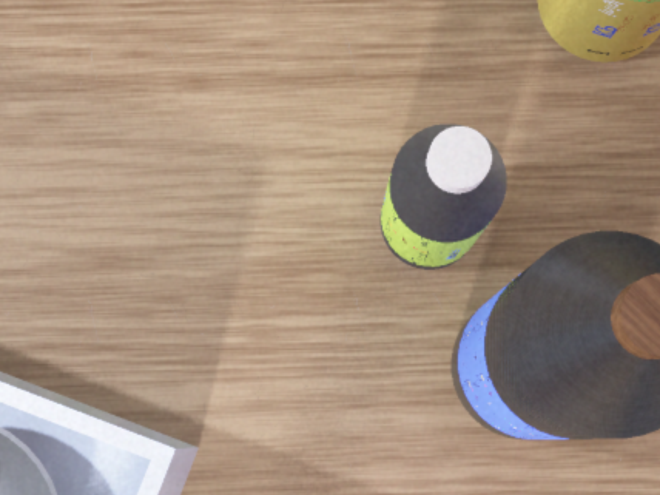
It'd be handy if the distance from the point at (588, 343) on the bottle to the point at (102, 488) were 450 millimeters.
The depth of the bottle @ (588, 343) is 479 millimeters.
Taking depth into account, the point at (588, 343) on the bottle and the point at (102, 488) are 365 millimeters apart.
